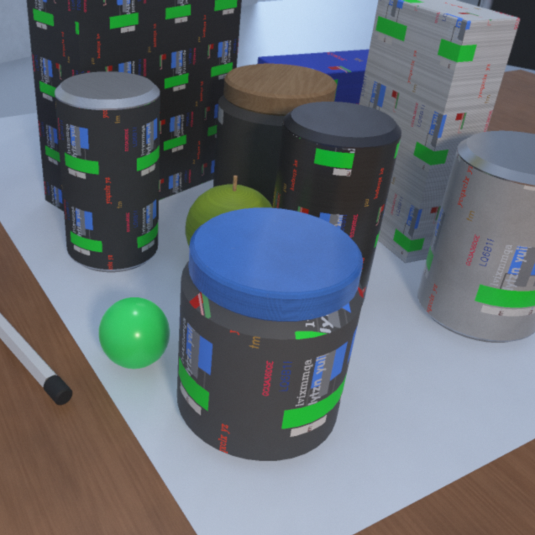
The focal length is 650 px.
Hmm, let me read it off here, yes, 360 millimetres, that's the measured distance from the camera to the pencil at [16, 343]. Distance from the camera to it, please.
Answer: 360 millimetres
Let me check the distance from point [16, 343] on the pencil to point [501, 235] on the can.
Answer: About 272 millimetres
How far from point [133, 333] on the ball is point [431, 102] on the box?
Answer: About 242 millimetres
